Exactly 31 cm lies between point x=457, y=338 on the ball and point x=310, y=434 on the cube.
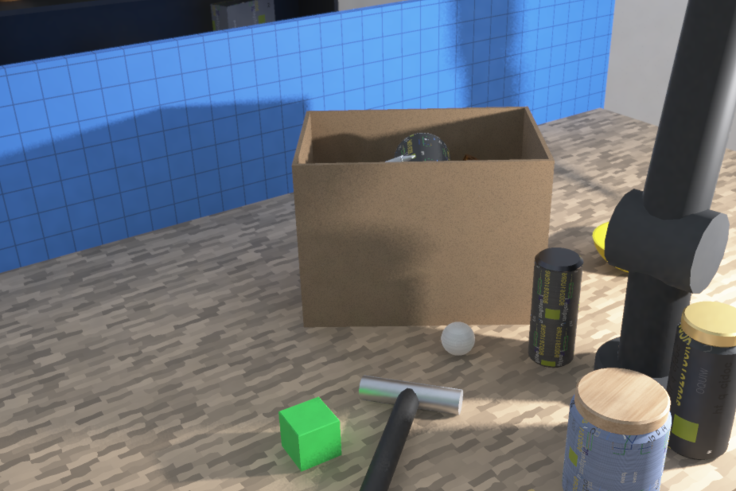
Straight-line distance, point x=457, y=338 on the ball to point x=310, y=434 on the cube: 31 cm.
